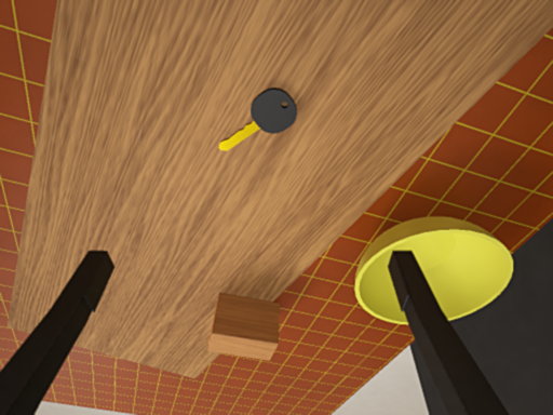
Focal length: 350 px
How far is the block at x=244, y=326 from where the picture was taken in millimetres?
308 mm
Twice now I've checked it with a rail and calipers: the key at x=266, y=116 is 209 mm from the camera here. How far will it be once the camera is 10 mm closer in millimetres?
199 mm
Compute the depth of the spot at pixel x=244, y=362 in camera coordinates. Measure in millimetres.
421 mm
